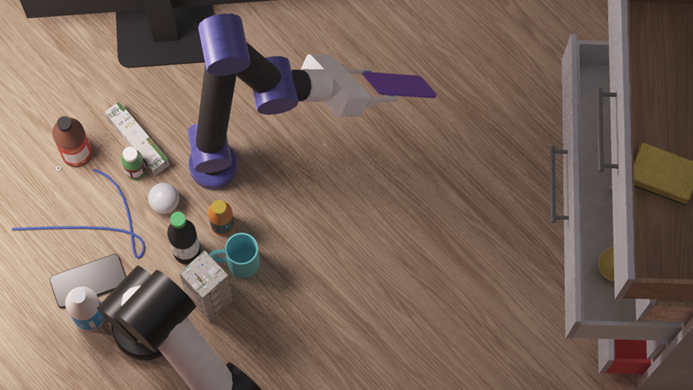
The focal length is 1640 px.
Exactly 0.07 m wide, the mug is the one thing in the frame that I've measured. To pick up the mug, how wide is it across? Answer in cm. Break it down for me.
True span = 7.0 cm (your figure)
So the width is 7.0 cm.
